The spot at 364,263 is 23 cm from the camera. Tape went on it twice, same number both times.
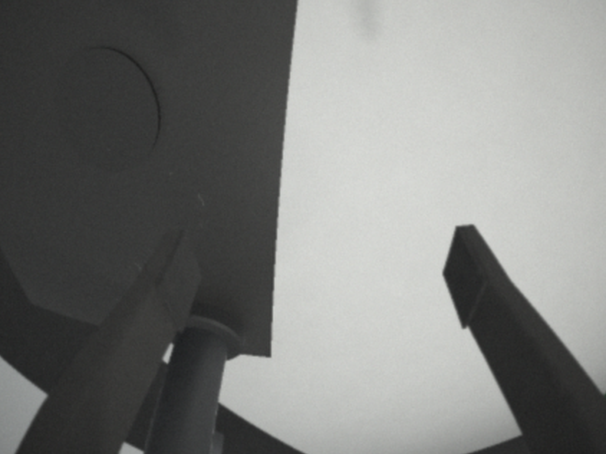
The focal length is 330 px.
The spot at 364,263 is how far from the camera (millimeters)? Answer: 230
